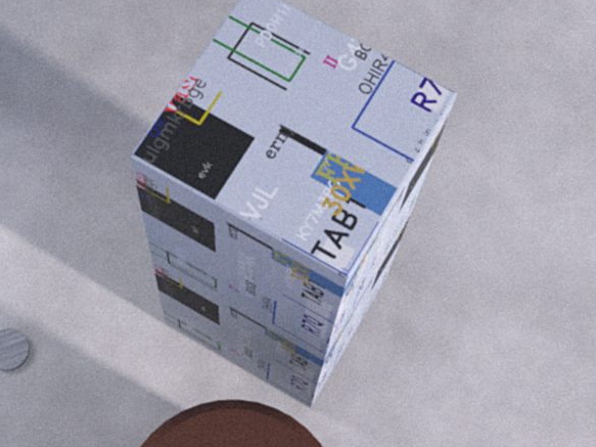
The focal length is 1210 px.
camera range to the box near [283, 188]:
35.1 centimetres
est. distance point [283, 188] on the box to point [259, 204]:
0.9 centimetres
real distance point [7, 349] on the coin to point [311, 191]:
21.9 centimetres
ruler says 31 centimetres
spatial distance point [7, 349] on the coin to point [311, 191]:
31 centimetres
